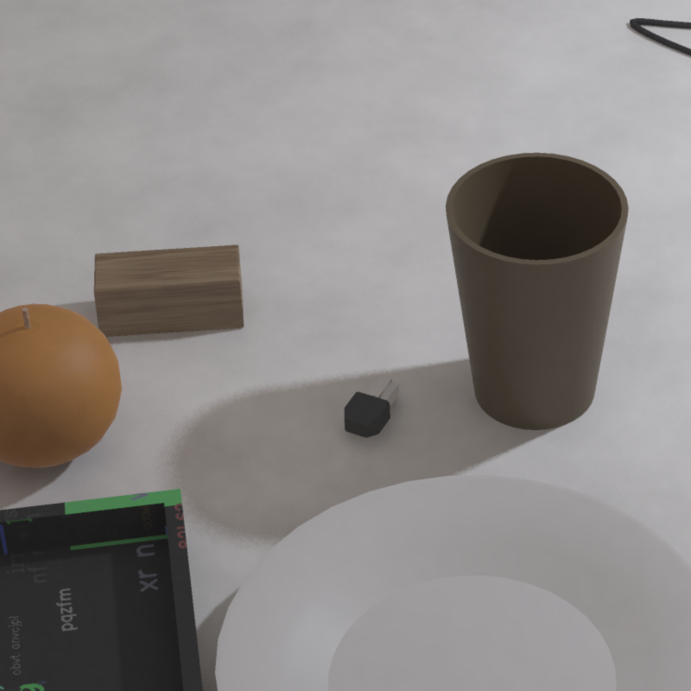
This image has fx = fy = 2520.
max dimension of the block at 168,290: 0.069 m
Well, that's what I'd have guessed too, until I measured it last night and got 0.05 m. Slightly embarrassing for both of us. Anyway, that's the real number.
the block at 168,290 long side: 0.05 m
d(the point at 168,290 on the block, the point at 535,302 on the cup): 0.142 m
